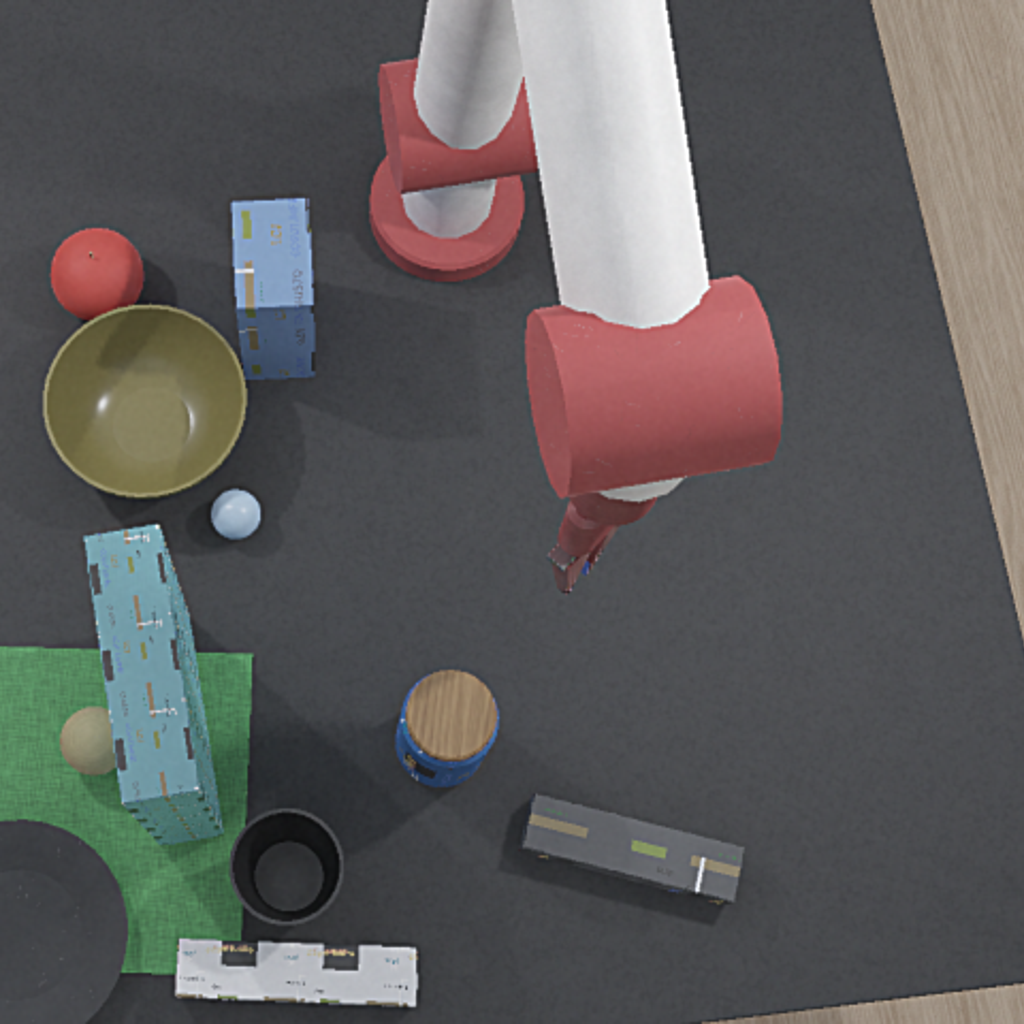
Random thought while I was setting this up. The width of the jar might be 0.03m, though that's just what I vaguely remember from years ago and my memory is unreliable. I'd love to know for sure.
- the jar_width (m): 0.07
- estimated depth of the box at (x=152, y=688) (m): 1.23
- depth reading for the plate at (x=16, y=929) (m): 1.47
